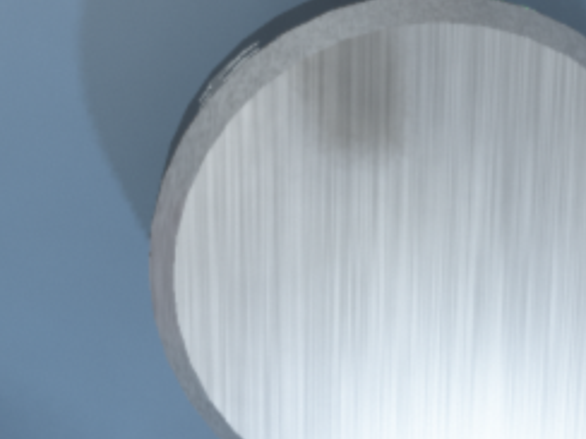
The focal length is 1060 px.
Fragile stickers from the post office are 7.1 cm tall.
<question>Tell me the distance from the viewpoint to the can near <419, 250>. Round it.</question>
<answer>Looks like 16 cm.</answer>
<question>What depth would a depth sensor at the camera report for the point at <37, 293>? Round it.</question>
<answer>I'd say 20 cm.</answer>
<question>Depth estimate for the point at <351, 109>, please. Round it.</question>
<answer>Estimated at 15 cm.</answer>
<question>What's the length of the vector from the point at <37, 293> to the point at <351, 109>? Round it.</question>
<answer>That's roughly 8 cm.</answer>
